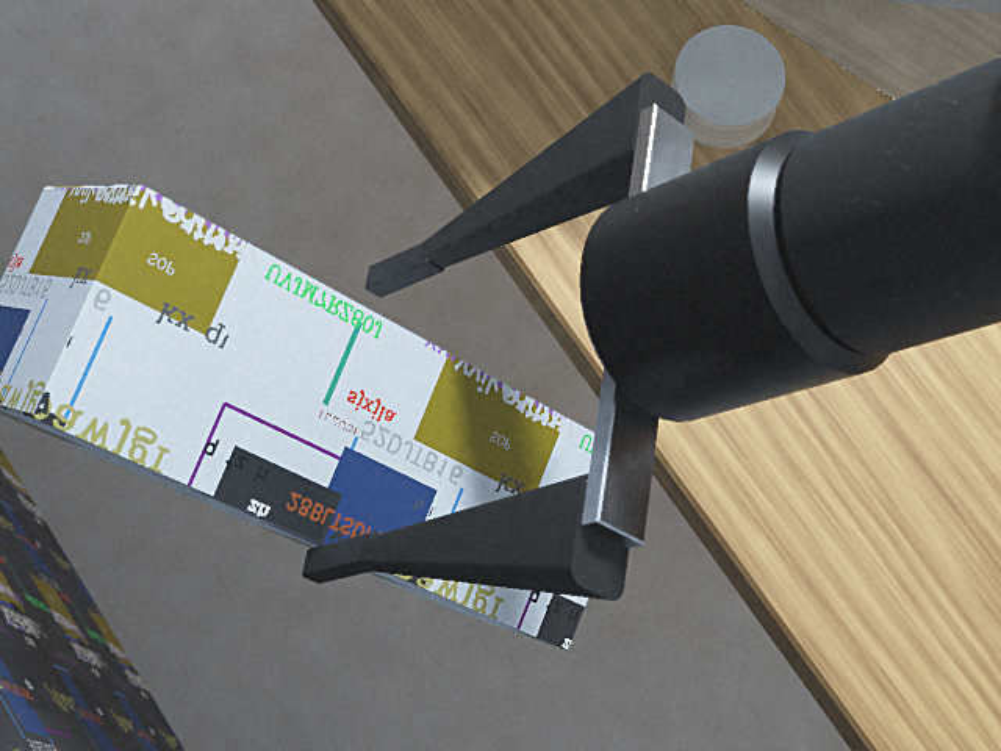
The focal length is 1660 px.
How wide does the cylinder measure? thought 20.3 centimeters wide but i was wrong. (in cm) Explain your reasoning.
Depth ~ 64.8 cm
Edge pixels: (675, 69), (777, 103)
Apparent span = sqrt((777 - 675)**2 + (103 - 69)**2) = 108 px
Actual span = depth * apparent span / focal length = 64.8 * 108 / 1660 = 4.2 cm
